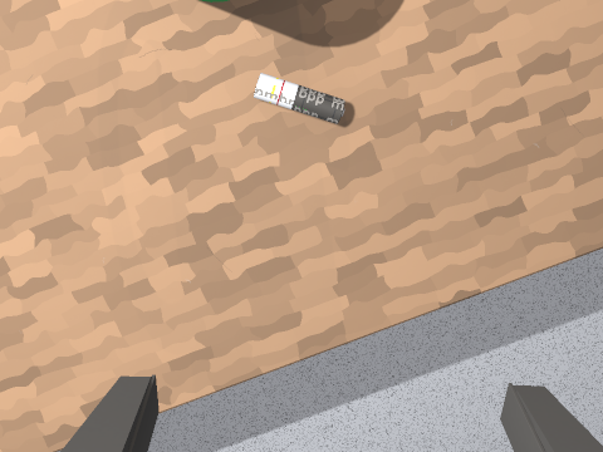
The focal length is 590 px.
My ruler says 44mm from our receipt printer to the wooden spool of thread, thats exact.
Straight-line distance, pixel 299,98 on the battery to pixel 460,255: 138mm.
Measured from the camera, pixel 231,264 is 362mm away.
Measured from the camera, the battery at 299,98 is 327mm away.
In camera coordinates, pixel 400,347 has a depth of 1086mm.
